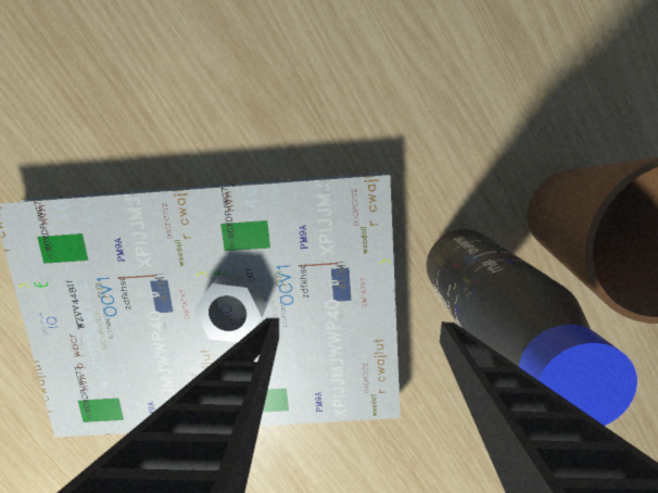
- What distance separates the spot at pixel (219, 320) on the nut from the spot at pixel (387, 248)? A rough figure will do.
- Approximately 10 cm
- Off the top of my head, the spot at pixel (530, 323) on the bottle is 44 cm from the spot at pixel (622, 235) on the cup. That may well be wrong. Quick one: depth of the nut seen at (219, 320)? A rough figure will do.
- Approximately 24 cm
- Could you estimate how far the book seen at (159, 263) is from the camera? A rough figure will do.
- Approximately 24 cm
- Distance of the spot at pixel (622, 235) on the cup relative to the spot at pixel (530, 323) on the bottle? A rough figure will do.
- Approximately 13 cm
